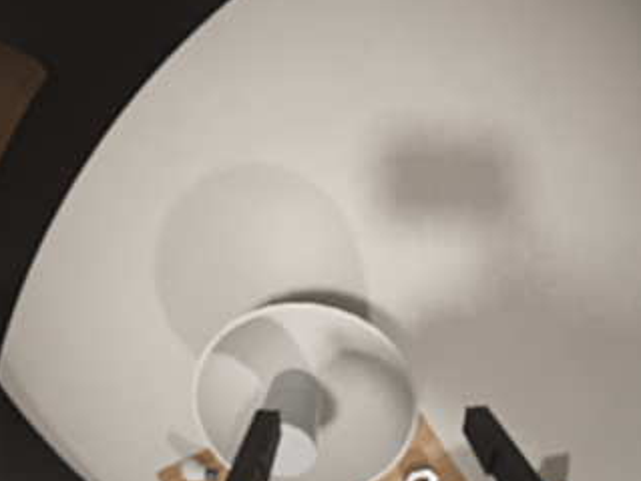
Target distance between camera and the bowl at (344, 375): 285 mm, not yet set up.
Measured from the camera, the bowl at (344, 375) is 241 mm away.
